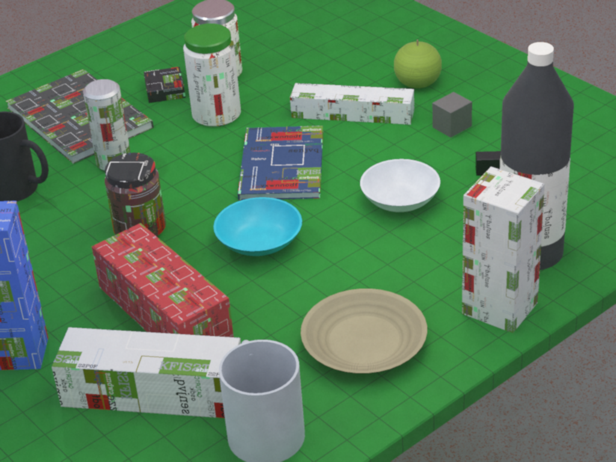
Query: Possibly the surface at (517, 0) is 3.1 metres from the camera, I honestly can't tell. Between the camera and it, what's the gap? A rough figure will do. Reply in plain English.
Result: The surface at (517, 0) sits 3.7 metres from the camera.
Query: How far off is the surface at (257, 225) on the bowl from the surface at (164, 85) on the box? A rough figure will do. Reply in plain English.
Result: Straight-line distance, the surface at (164, 85) on the box to the surface at (257, 225) on the bowl: 0.4 metres.
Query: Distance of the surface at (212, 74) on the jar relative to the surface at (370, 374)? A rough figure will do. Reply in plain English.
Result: Straight-line distance, the surface at (212, 74) on the jar to the surface at (370, 374): 0.6 metres.
